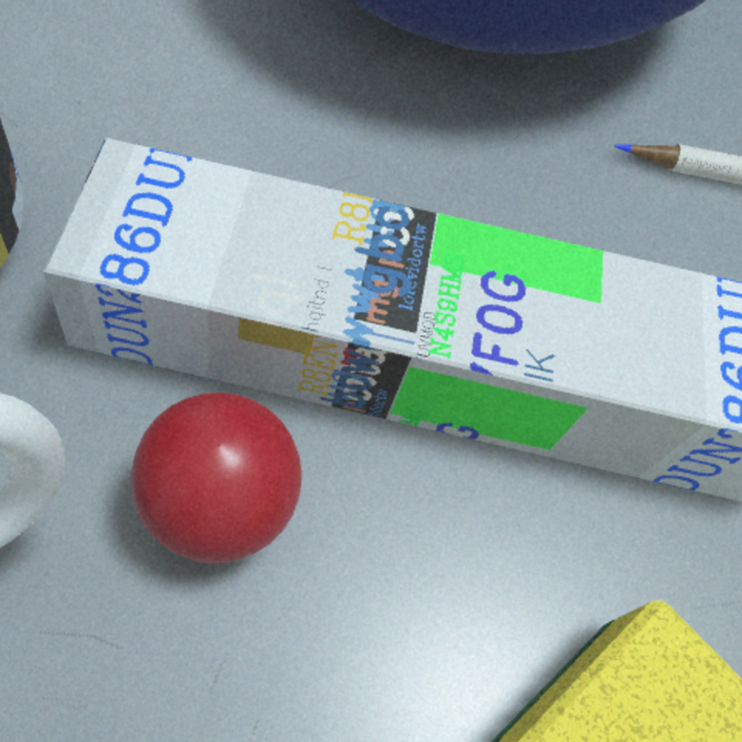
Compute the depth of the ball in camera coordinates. Roughly 17 cm.
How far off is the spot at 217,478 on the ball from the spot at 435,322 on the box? Roughly 6.6 cm.
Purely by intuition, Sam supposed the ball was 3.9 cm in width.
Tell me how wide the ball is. Roughly 3.8 cm.
